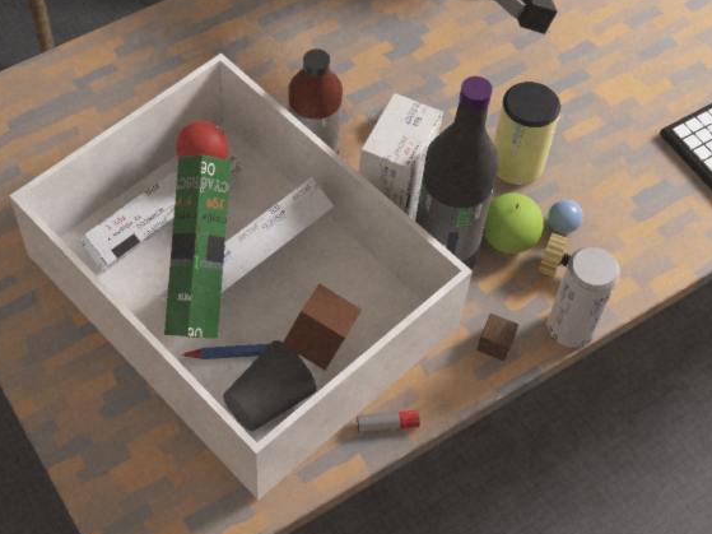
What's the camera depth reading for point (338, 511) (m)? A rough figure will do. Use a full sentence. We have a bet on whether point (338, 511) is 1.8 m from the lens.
Point (338, 511) sits 2 m from the camera.
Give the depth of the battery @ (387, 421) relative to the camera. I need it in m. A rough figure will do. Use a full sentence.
Measured from the camera, the battery @ (387, 421) is 1.4 m away.
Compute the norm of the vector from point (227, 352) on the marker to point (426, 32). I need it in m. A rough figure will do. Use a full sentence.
The Euclidean distance from point (227, 352) on the marker to point (426, 32) measures 0.5 m.
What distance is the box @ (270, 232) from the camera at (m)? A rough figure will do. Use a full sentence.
The camera sees the box @ (270, 232) at a depth of 1.4 m.
